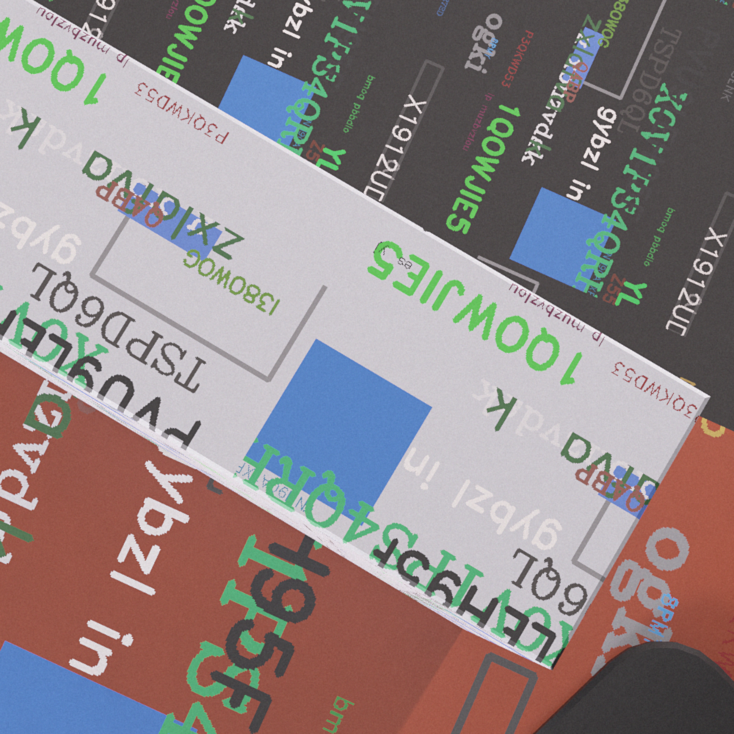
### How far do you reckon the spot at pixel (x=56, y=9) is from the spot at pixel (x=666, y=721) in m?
0.905 m.

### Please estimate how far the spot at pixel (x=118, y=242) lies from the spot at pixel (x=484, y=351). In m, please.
0.068 m.

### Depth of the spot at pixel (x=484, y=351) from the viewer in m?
0.329 m.

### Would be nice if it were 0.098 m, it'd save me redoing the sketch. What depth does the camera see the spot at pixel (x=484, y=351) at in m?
0.329 m.

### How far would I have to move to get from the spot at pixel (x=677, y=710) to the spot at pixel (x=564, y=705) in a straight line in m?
0.037 m.

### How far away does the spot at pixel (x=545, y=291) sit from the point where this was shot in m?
1.341 m.

